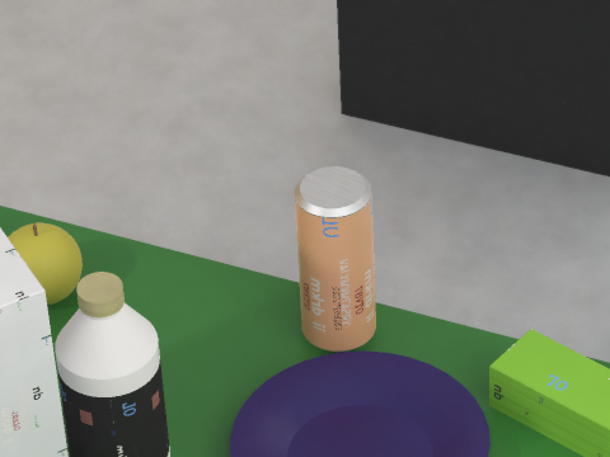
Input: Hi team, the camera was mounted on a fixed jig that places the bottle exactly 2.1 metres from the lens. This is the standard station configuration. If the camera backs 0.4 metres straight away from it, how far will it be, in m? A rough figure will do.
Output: 2.5 metres
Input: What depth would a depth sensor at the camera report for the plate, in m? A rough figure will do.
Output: 2.2 metres
